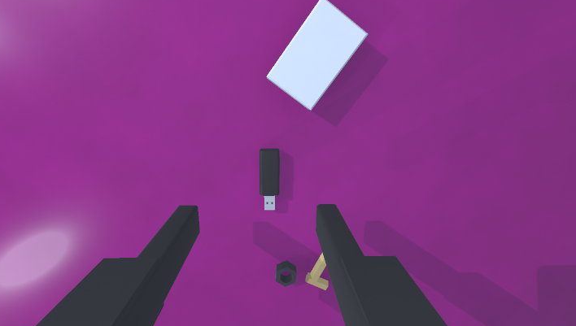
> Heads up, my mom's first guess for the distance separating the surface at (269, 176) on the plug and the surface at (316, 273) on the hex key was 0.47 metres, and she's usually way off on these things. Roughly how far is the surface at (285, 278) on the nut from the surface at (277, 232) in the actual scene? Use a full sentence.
From the surface at (285, 278) on the nut to the surface at (277, 232) it is 0.04 metres.
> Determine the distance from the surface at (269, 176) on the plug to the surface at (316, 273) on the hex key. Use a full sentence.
Taking depth into account, the surface at (269, 176) on the plug and the surface at (316, 273) on the hex key are 0.091 metres apart.
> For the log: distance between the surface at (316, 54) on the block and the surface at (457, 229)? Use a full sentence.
Measured in 3D, the distance from the surface at (316, 54) on the block to the surface at (457, 229) is 0.179 metres.
